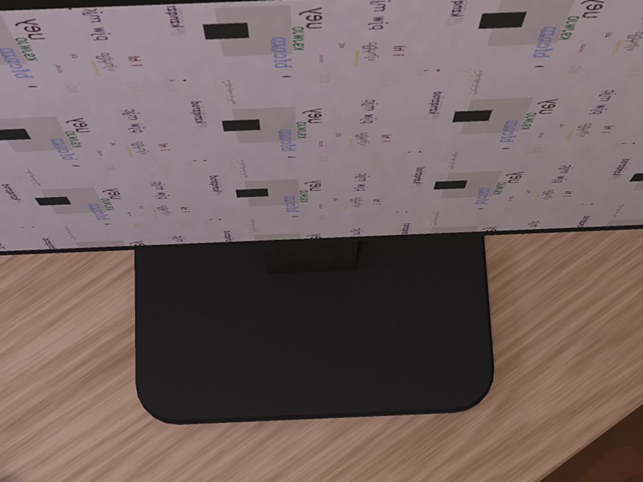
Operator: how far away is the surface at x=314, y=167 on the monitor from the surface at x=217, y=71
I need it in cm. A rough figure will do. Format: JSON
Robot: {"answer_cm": 12}
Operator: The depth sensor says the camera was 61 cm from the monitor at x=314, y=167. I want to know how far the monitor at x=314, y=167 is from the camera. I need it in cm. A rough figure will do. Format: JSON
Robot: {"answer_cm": 61}
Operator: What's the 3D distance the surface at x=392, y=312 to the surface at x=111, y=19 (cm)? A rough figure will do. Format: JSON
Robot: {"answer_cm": 42}
